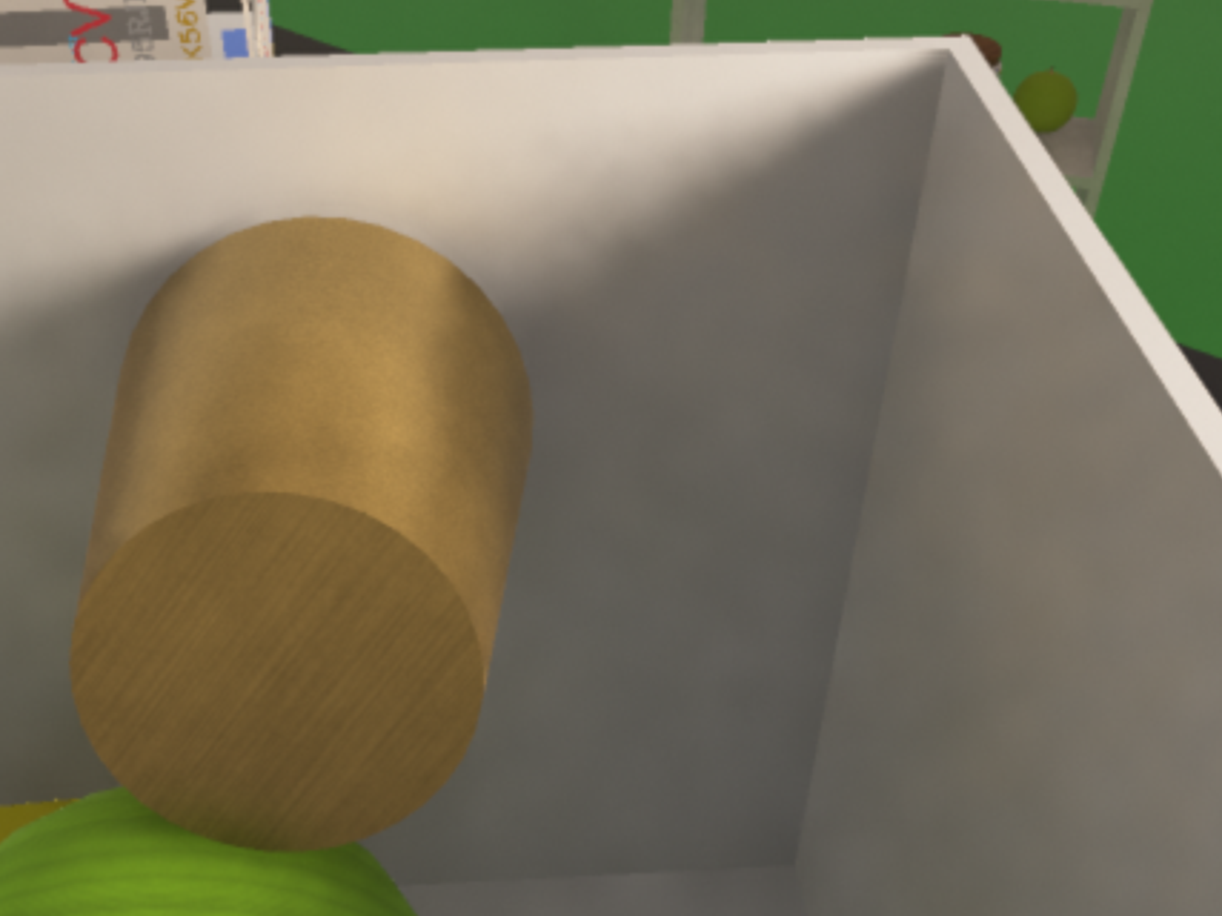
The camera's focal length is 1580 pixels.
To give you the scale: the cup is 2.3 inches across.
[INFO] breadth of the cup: 2.3 inches
